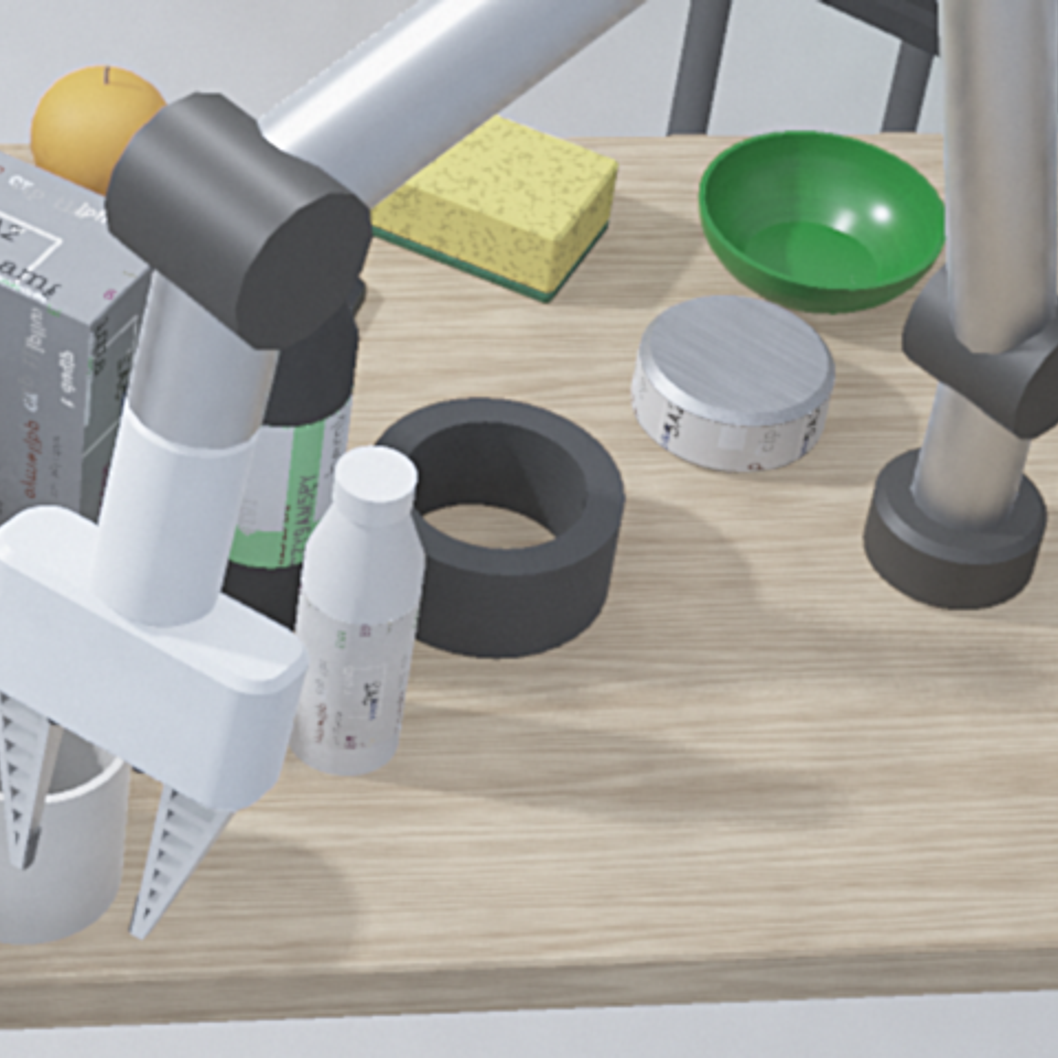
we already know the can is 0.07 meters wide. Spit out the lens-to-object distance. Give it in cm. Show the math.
Actual span ≈ 7.0 cm (from the question)
Endpoints: (638, 362), (827, 406)
Apparent span = sqrt((827 - 638)^2 + (406 - 362)^2) = 194 px
Focal length ≈ 4060 px
Distance = focal length * actual span / apparent span = 4060 * 7.0 / 194 = 146.5 cm
